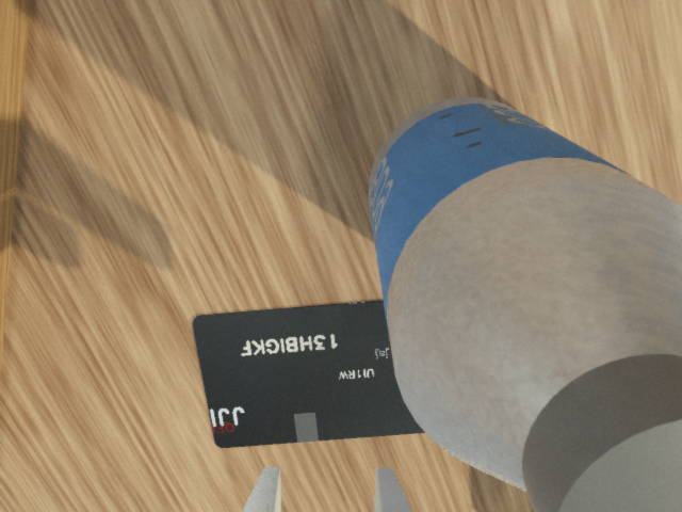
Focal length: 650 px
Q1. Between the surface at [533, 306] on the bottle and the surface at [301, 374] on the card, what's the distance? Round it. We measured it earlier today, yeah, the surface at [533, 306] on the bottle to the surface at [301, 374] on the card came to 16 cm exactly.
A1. 16 cm.

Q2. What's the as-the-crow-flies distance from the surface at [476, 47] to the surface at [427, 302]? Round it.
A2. 12 cm.

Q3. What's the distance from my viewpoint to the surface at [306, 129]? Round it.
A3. 22 cm.

